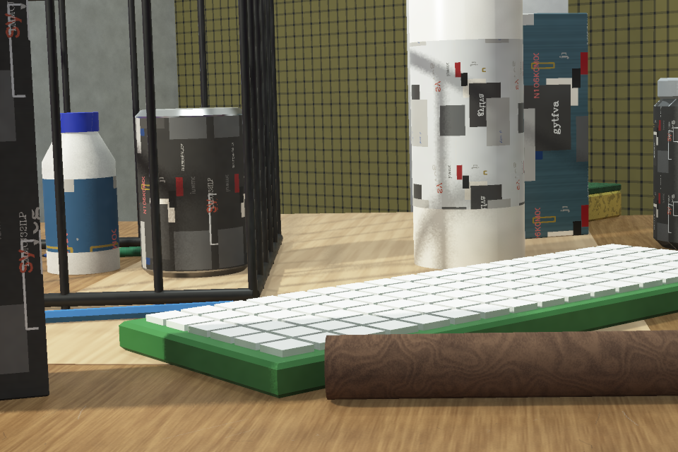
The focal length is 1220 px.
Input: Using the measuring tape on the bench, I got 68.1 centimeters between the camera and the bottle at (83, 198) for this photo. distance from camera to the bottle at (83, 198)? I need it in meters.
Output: 0.681
